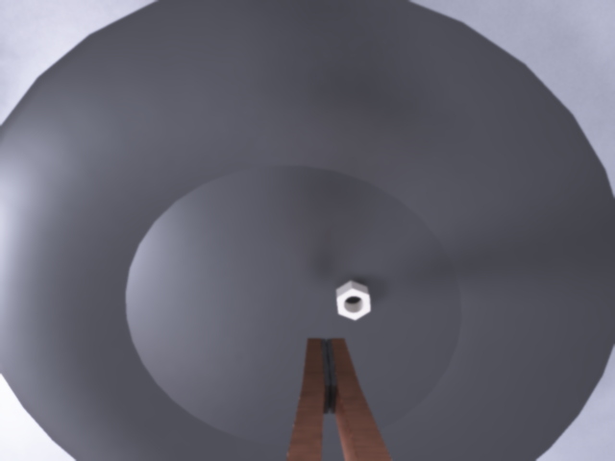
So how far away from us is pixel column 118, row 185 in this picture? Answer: 130 mm
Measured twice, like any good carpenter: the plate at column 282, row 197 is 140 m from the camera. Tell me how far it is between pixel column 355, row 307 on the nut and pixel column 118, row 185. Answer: 104 mm
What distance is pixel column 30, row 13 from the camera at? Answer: 119 mm
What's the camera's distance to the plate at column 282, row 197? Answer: It looks closer to 135 mm, so I'd double-check that 140 m.
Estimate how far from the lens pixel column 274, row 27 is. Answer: 104 mm
